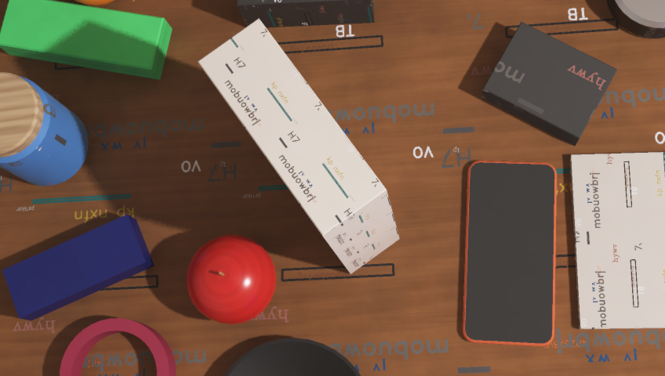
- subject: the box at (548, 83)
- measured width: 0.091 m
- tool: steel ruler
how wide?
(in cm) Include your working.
True size ≈ 9.1 cm (as stated)
Answer: 9.1 cm
